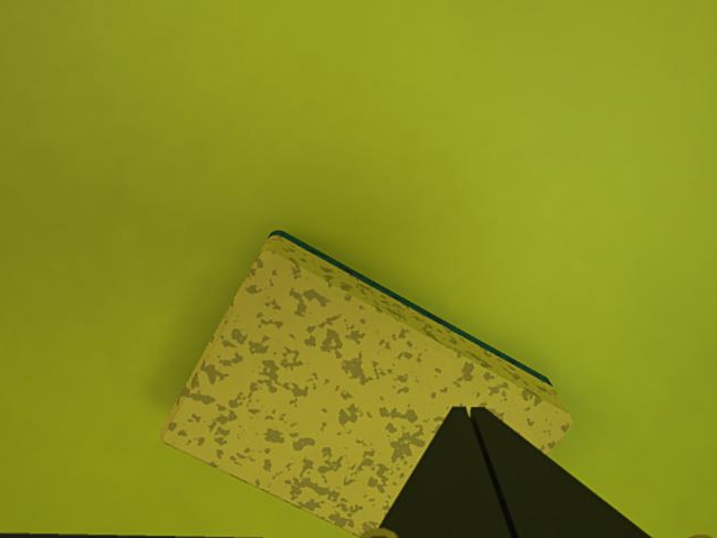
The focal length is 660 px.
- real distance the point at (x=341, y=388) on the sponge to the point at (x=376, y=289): 1.3 inches
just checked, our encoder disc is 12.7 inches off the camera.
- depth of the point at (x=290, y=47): 7.8 inches
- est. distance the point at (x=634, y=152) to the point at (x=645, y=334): 2.5 inches
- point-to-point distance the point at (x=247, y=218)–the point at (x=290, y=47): 2.2 inches
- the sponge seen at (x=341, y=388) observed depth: 7.9 inches
